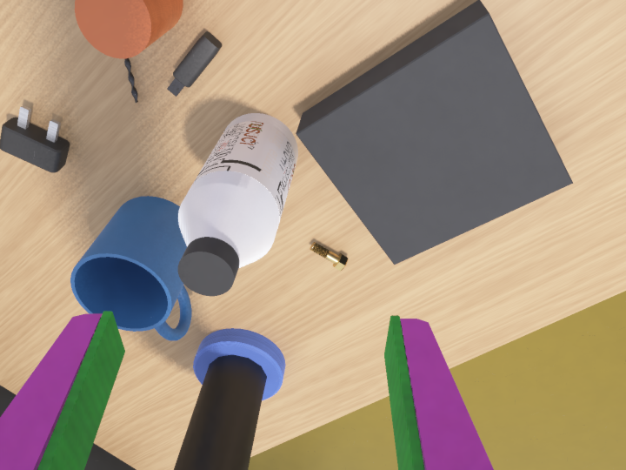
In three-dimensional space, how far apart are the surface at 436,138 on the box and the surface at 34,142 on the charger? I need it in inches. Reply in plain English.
About 11.4 inches.
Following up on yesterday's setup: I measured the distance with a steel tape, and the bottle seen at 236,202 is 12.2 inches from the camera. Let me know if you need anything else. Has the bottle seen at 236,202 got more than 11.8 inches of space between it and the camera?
Yes
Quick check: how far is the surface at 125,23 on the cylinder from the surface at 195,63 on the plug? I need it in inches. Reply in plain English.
2.5 inches
